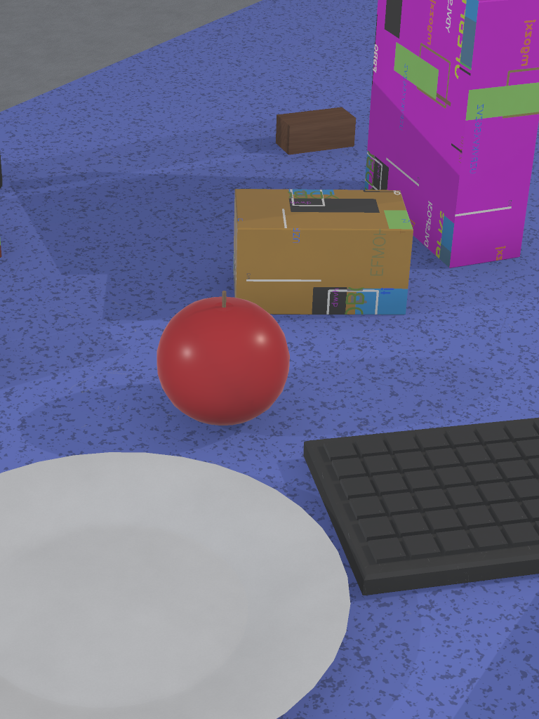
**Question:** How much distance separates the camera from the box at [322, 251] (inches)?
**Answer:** Around 37.1 inches

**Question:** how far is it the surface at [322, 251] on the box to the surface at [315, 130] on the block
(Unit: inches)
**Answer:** Around 12.4 inches

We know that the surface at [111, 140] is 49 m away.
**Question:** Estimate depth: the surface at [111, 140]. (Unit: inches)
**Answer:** About 49.1 inches, going by the photo. Is 49 m a typo?

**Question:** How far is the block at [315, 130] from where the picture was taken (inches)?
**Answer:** Around 48.4 inches

